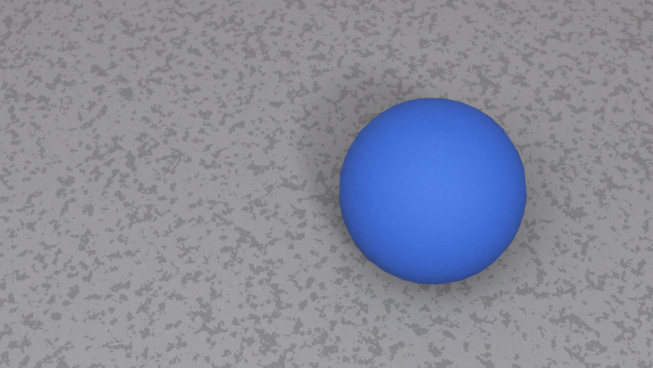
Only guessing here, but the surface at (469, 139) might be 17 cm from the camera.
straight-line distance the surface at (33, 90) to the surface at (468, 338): 18 cm.
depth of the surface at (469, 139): 27 cm.
